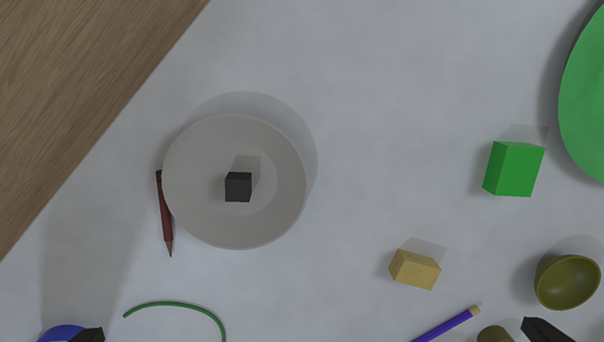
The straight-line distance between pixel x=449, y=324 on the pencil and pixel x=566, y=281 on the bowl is 168 mm.
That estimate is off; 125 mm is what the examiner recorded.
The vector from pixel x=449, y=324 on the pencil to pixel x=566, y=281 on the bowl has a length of 125 mm.
